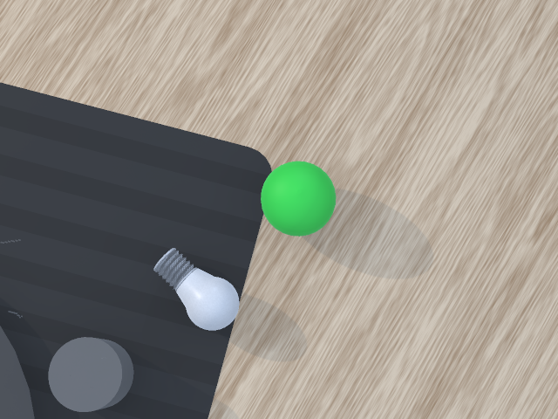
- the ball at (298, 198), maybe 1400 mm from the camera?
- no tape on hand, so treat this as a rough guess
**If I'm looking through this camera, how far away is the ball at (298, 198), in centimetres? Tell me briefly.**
46.7 centimeters, roughly.

